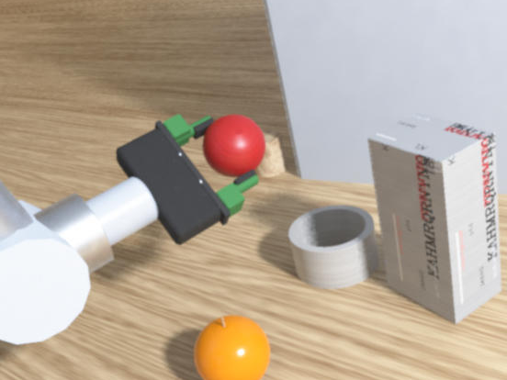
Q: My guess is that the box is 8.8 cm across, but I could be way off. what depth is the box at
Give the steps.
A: Physical size ~ 10.8 cm
Edges: (379, 220), (497, 215)
Apparent size = sqrt((497 - 379)**2 + (220 - 215)**2) = 118 px
Focal length ~ 650 px
Depth = focal length * physical size / apparent size = 650 * 10.8 / 118 = 59.5 cm
